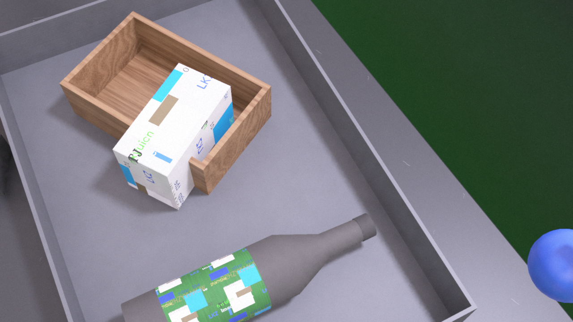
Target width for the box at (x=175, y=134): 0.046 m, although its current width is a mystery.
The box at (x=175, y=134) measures 0.1 m across.
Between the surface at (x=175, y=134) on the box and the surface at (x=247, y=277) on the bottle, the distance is 0.193 m.
